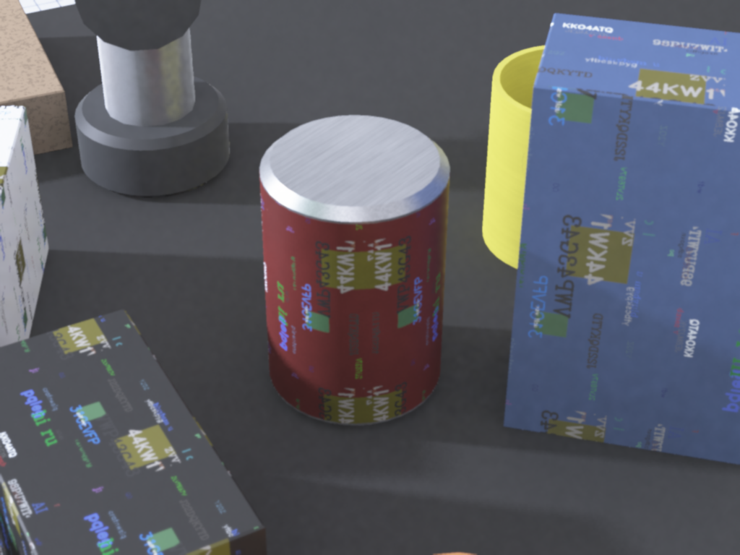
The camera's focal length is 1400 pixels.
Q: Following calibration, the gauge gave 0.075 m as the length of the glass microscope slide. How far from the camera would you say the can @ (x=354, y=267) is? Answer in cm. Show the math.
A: Physical size: about 12.7 cm
Edge pixels: (354, 115), (354, 425)
Size in the image = 425 - 115 = 310 px
Depth = focal length * physical size / size in the image = 1400 * 12.7 / 310 = 57.4 cm
